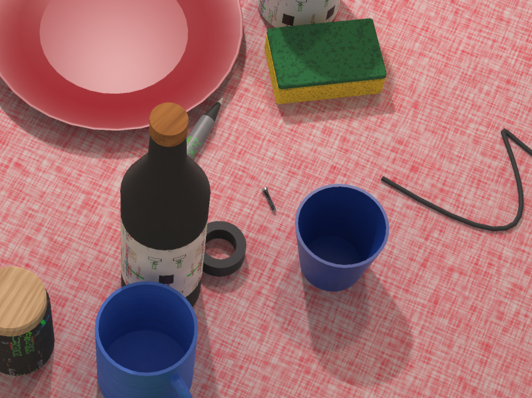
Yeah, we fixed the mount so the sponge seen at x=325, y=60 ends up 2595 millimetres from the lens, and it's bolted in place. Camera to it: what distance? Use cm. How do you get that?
Depth ≈ 259.5 cm (your figure)
No estimate is needed, so the answer is 259.5 cm.
